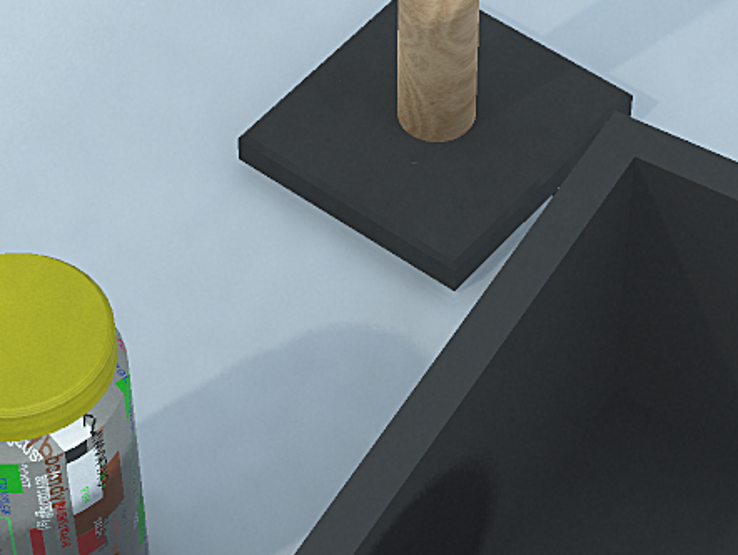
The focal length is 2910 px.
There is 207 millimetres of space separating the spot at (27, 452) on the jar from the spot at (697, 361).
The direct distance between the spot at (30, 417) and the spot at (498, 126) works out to 245 millimetres.
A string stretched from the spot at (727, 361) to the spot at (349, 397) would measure 116 millimetres.
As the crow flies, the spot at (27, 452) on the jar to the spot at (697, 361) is 207 millimetres.
